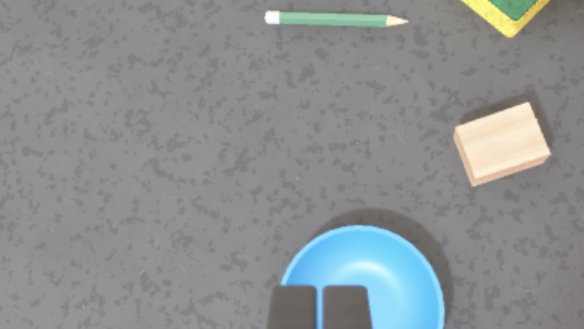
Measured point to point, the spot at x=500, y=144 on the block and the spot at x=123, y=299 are 279 mm apart.
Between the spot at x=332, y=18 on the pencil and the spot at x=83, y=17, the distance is 203 mm.
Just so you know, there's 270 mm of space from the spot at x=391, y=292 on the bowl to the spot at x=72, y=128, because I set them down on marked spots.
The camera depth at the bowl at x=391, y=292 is 411 mm.
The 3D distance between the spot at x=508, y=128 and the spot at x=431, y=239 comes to 88 mm.
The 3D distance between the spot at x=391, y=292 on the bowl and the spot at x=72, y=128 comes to 270 mm.
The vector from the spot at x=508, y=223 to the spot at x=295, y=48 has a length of 195 mm.
